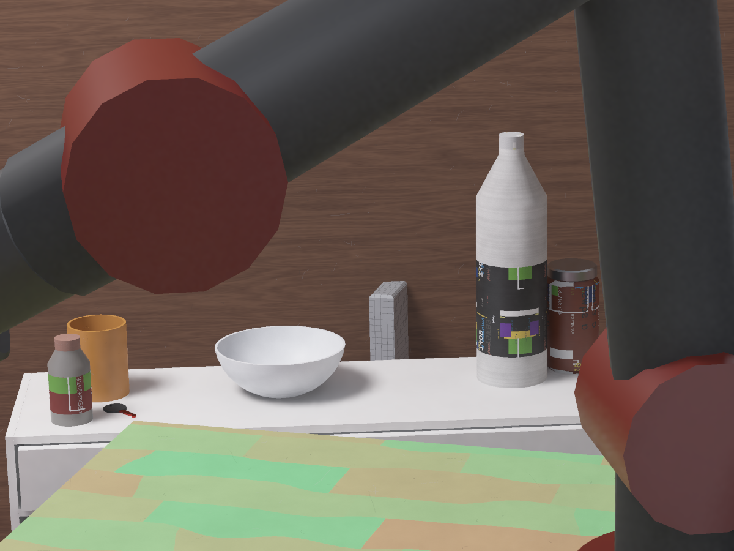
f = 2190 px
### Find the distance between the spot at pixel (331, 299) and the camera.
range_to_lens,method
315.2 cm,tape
315.2 cm

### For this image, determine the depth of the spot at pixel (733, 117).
311.3 cm

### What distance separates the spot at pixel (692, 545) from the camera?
112 cm

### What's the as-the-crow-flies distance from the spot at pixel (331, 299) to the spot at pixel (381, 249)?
10.3 cm

